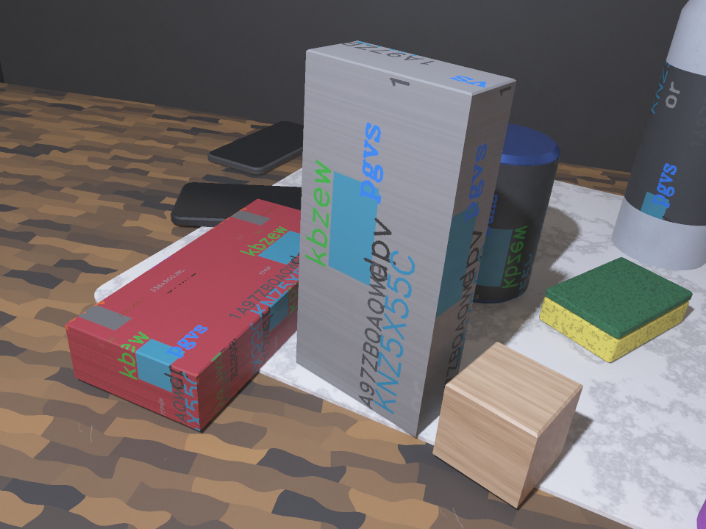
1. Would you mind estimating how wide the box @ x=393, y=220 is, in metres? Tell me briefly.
0.093 m or so.
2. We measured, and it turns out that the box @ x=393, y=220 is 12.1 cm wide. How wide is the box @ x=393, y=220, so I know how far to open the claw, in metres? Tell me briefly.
0.121 m, as you mentioned.
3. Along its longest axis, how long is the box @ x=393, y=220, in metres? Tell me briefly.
0.238 m.
